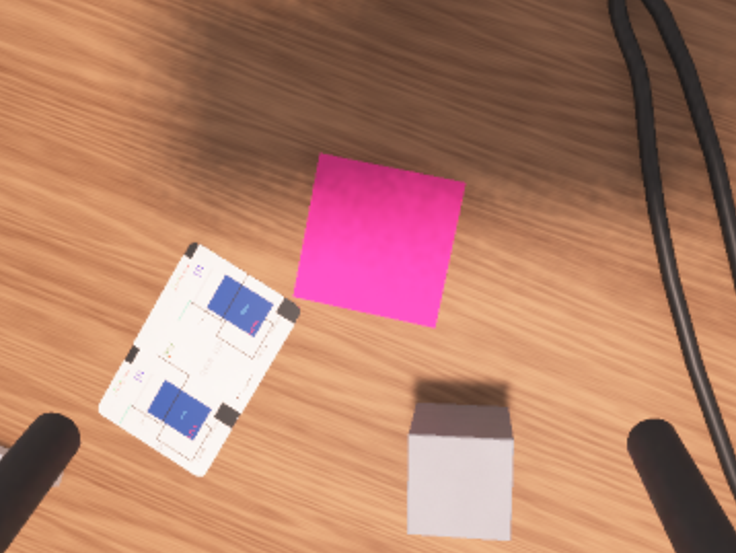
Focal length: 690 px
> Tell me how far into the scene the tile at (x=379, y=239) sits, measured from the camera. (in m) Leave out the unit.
0.272
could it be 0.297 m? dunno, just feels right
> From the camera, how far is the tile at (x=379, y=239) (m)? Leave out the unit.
0.272
